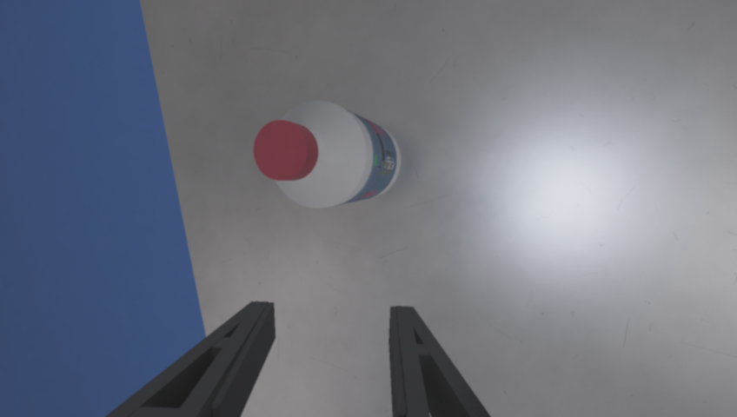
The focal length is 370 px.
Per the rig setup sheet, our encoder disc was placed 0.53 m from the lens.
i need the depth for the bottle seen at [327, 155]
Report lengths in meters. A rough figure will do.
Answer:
0.2 m.
